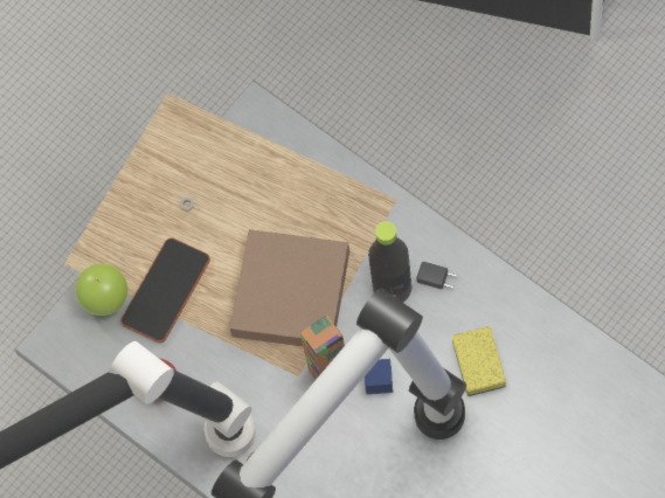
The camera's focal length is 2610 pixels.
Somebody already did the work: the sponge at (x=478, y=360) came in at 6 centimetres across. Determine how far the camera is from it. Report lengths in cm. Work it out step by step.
Actual size ≈ 6.0 cm (as stated)
Edge pixels: (460, 366), (498, 355)
Apparent size = √((498 − 460)² + (366 − 355)²) = 40 px
Depth = focal length × actual size ÷ apparent size = 2610 × 6.0 ÷ 40 = 391.5 cm
